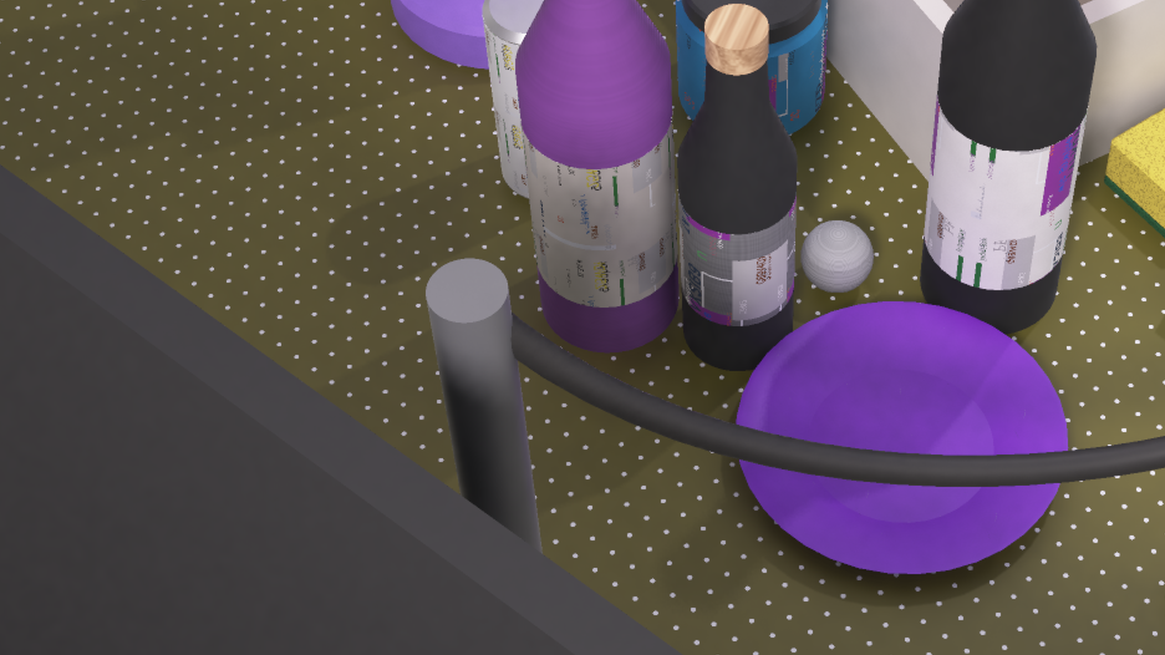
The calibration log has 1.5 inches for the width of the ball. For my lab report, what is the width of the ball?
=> 1.5 inches
